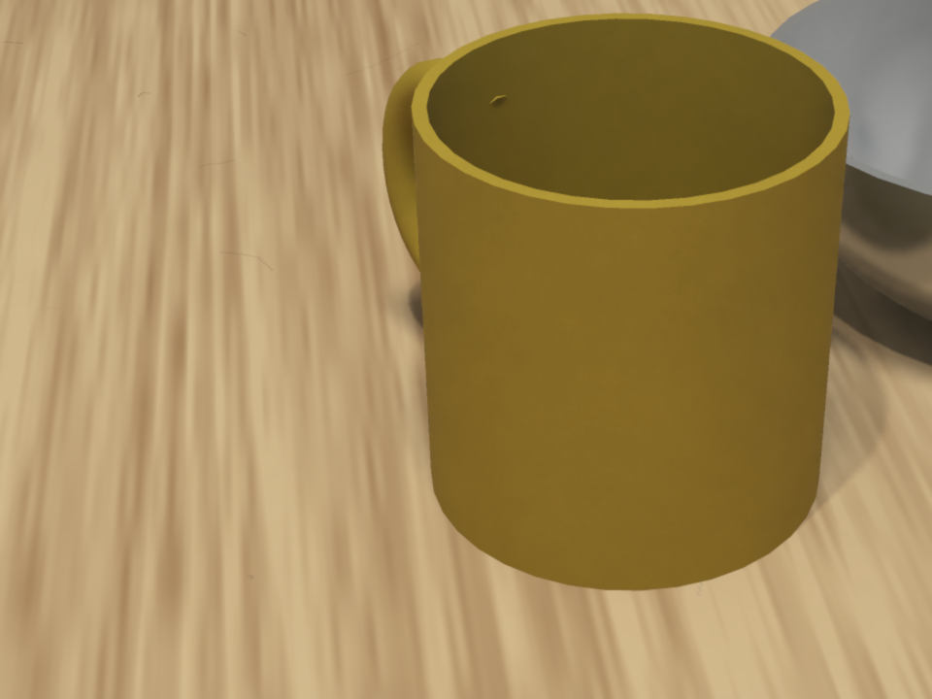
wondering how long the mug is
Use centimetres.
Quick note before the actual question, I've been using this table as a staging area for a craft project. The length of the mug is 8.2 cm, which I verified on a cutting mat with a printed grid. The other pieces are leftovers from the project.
8.2 centimeters
